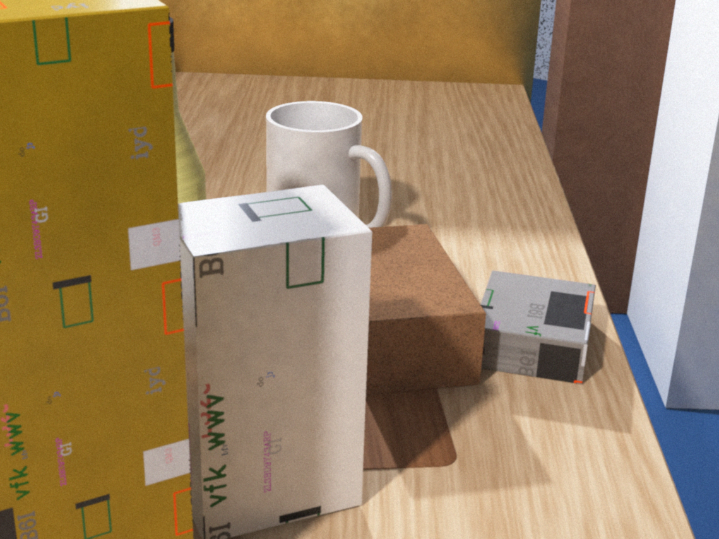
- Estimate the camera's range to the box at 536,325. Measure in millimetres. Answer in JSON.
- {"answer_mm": 733}
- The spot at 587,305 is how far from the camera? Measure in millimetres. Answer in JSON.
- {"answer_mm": 761}
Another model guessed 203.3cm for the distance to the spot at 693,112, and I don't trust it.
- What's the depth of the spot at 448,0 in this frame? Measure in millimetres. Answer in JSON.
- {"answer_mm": 1299}
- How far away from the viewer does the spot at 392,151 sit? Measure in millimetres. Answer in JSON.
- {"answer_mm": 1118}
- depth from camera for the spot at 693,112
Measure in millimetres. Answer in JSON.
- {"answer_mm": 1927}
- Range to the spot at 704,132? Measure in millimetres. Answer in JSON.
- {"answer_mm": 1857}
